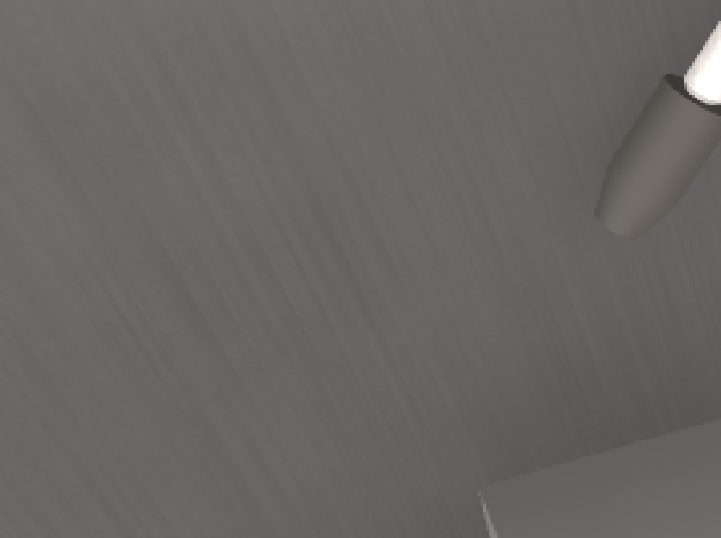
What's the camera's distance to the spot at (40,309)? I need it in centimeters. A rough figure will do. ~20 cm
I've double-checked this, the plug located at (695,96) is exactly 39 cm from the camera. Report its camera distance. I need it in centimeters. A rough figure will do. 39 cm
